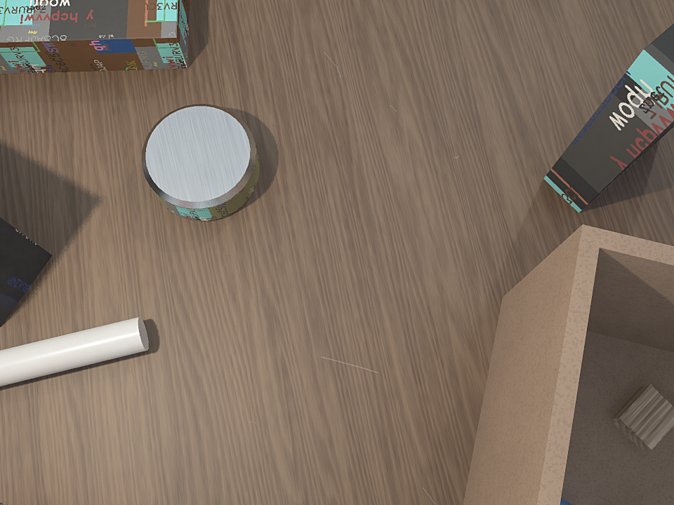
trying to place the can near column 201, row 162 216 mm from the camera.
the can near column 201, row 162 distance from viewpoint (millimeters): 509
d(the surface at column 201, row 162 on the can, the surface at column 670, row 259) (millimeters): 319
